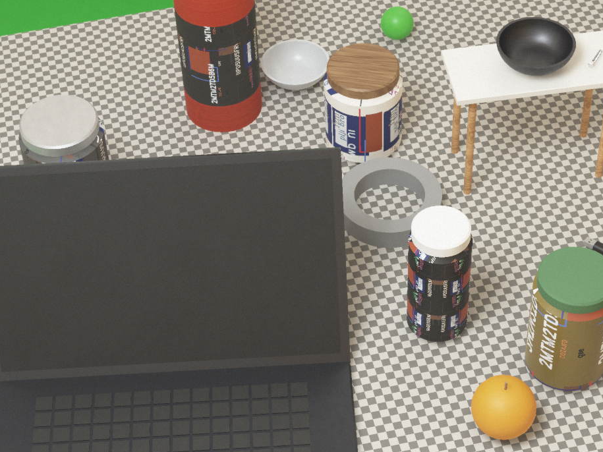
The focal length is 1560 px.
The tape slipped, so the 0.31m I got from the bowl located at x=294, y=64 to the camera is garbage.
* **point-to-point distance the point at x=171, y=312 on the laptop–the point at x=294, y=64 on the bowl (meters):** 0.45
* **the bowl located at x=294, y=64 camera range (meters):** 1.85
